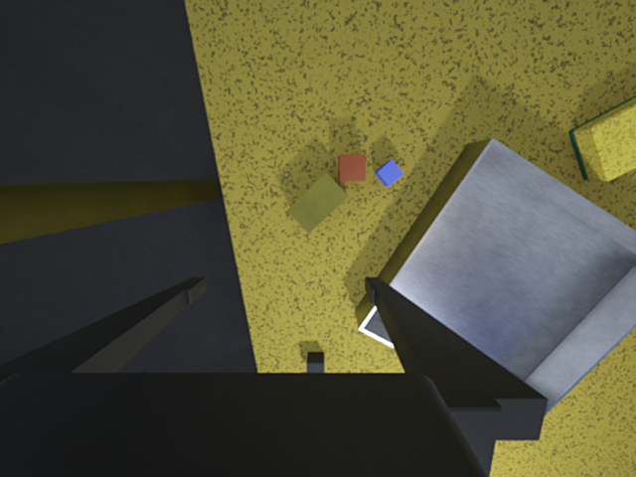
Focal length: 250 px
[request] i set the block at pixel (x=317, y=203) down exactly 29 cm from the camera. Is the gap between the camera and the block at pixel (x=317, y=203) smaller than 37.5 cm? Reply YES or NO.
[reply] YES
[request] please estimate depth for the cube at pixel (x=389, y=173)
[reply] Seen from the camera, the cube at pixel (x=389, y=173) lies at a depth of 28.7 cm.
